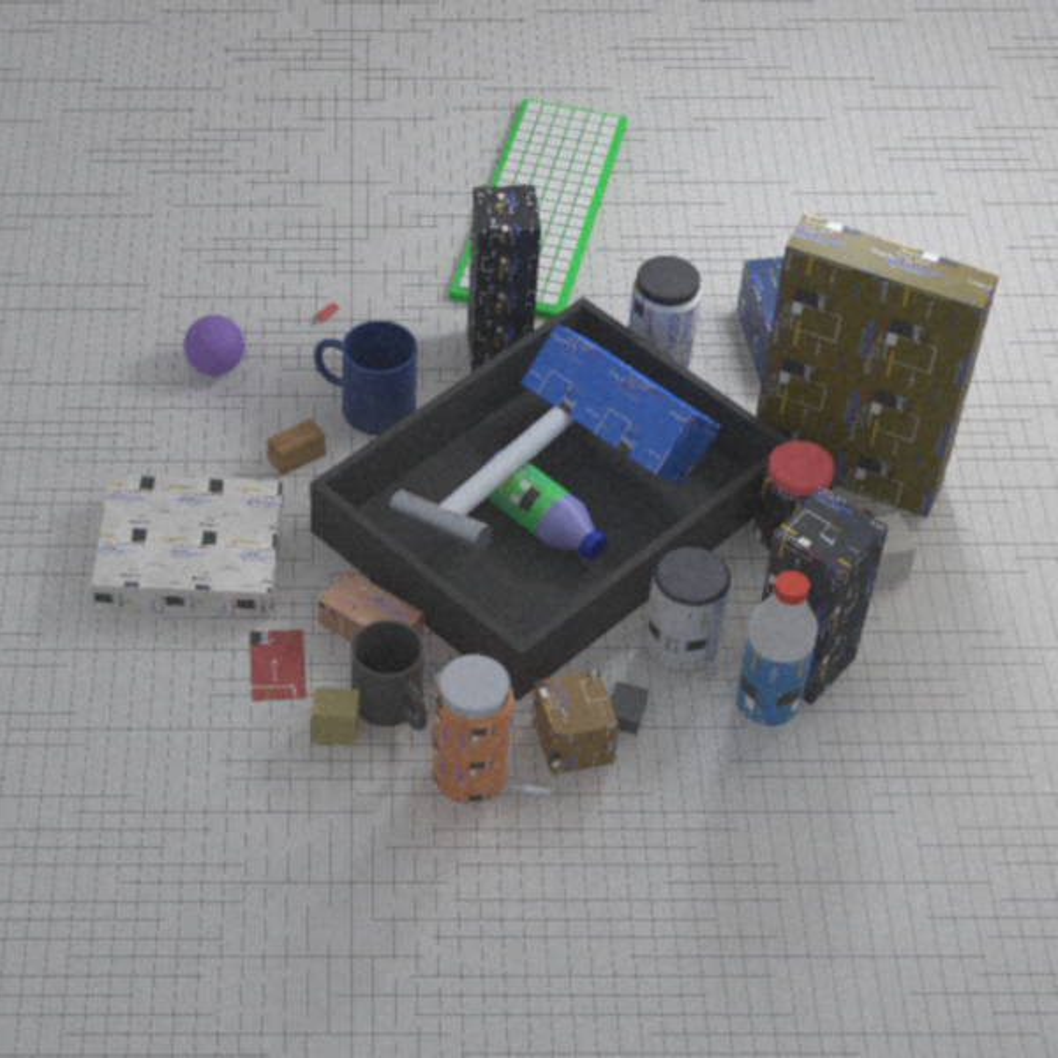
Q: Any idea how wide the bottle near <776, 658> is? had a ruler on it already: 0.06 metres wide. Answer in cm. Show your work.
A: Actual size = 6.0 cm (from the question)
There's nothing to calculate: the width is 6.0 cm.
